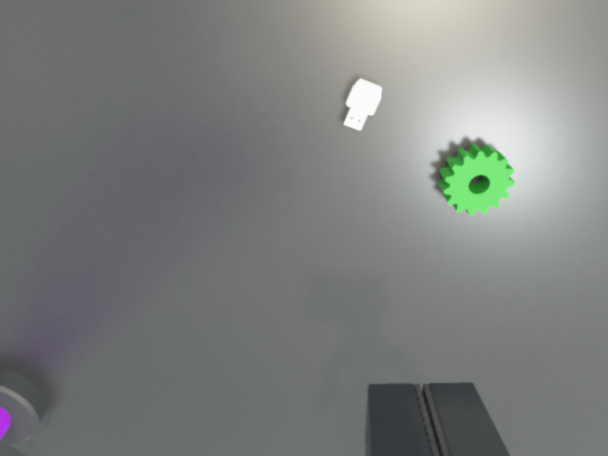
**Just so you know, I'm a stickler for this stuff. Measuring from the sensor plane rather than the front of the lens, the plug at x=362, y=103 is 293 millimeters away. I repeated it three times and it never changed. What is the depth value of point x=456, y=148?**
316 millimeters from the camera.

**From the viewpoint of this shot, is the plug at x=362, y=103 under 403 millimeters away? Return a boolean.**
true

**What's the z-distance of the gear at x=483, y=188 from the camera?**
318 millimeters from the camera.

